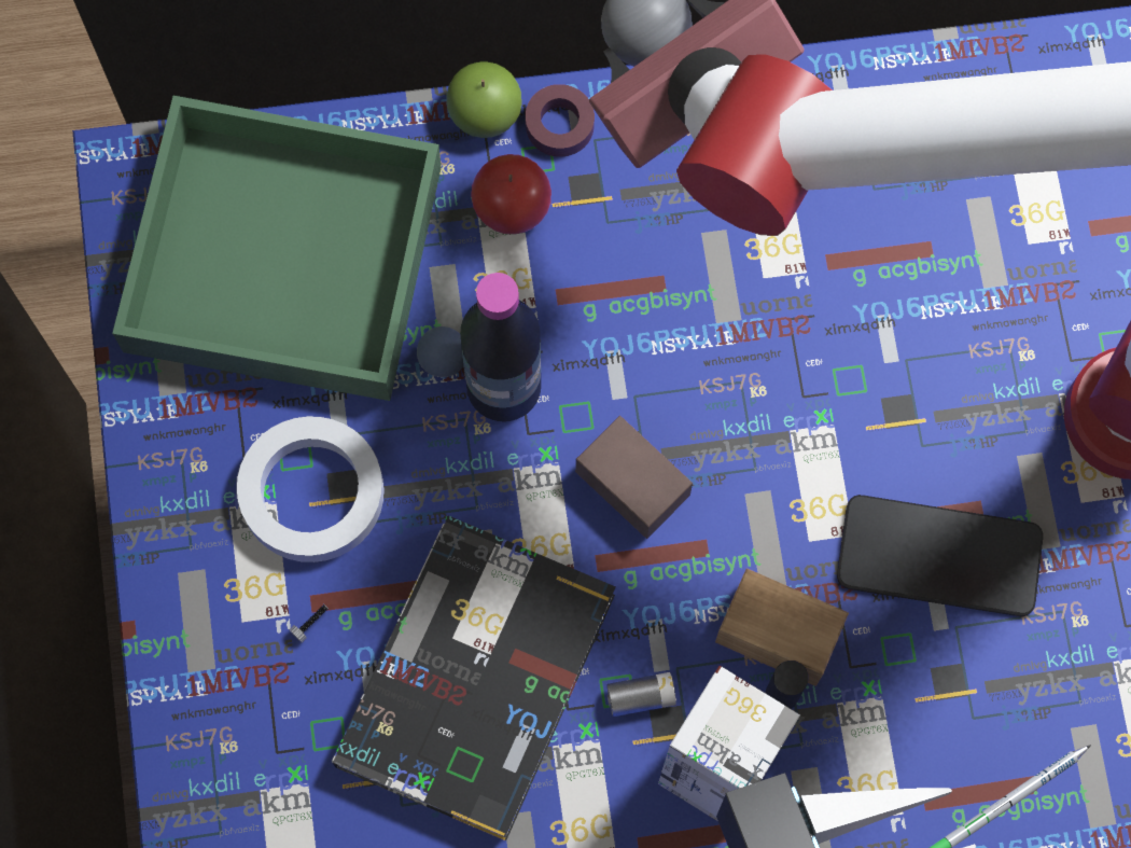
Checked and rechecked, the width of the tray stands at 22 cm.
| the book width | 14 cm. |
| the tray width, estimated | 22 cm. |
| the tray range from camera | 196 cm. |
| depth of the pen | 159 cm. |
